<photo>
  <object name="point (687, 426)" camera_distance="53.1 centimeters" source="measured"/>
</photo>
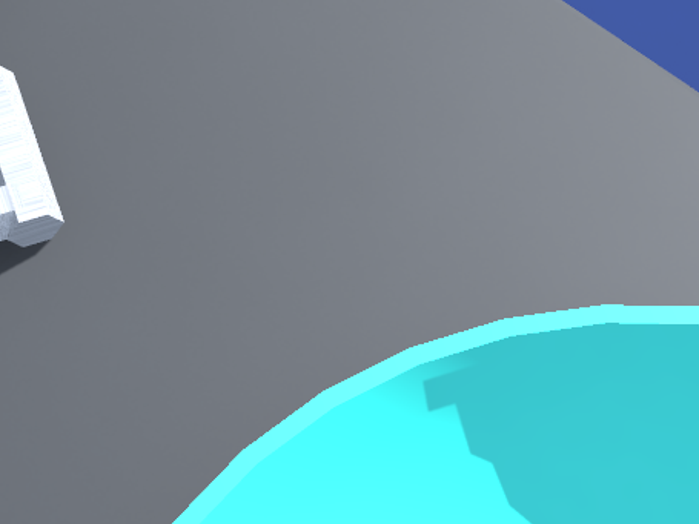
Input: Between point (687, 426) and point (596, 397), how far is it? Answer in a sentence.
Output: The distance from point (596, 397) to point (687, 426) is 1.8 centimeters.
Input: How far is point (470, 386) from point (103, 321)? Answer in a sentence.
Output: The 3D distance between point (470, 386) and point (103, 321) comes to 8.5 centimeters.
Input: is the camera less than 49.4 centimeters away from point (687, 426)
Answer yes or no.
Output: no
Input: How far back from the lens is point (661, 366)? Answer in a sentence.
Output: The depth of point (661, 366) is 52.6 centimeters.
